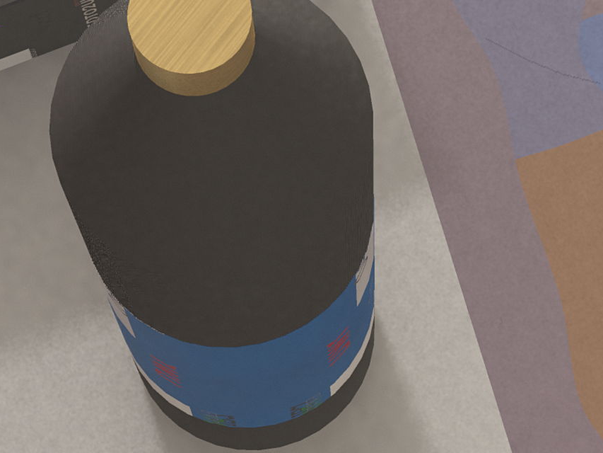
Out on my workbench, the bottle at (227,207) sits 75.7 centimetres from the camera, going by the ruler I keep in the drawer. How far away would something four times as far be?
302.8 centimetres

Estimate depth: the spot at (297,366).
92.1 centimetres

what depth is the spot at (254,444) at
103.4 centimetres

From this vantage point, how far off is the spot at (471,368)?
105.4 centimetres

